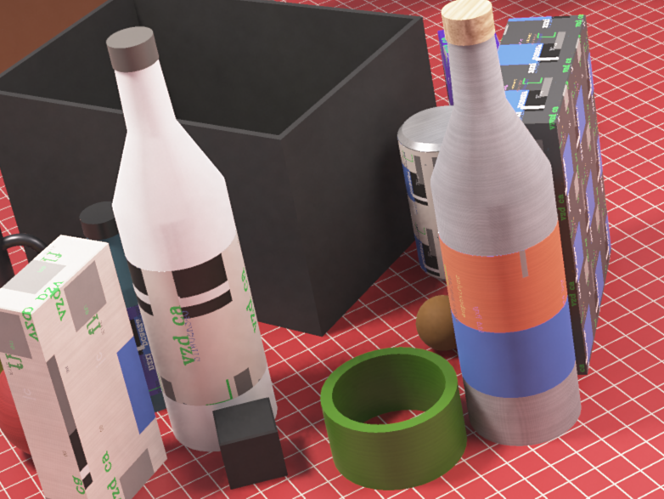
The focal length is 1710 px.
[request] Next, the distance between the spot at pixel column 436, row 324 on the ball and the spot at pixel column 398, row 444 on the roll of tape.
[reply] I'd say 14 cm.
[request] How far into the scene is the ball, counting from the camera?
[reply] It's about 121.3 cm away.
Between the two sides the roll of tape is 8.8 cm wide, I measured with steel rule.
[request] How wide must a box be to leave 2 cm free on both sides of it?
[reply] That would be 12.8 cm.
